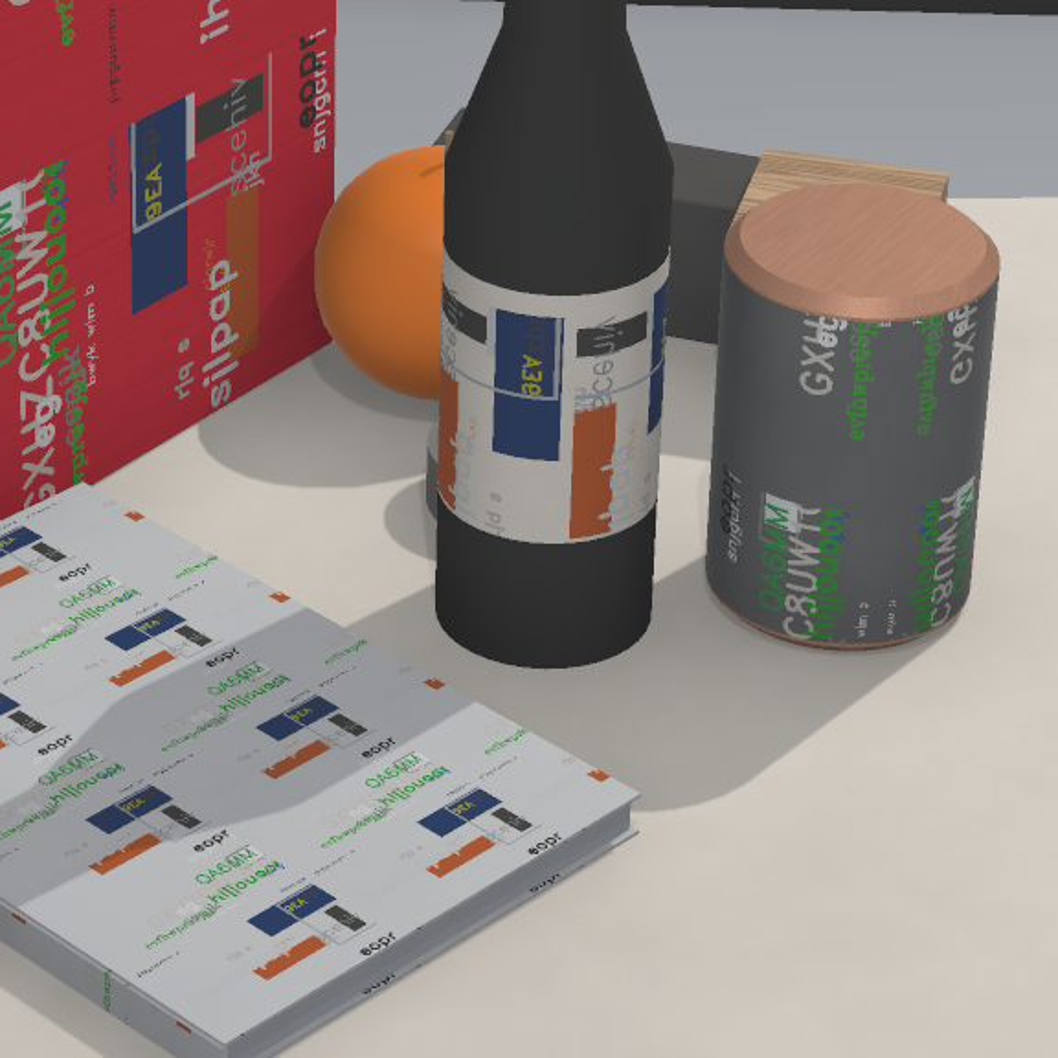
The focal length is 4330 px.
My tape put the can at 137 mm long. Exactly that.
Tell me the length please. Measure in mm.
137 mm
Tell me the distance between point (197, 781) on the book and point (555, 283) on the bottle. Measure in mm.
~169 mm
